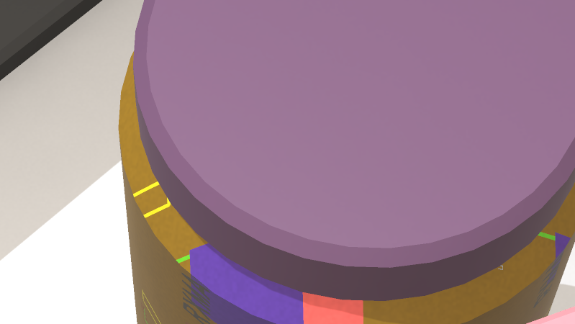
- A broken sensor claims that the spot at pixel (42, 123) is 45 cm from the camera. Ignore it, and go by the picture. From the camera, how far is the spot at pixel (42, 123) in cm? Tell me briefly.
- Approximately 43.9 centimetres.
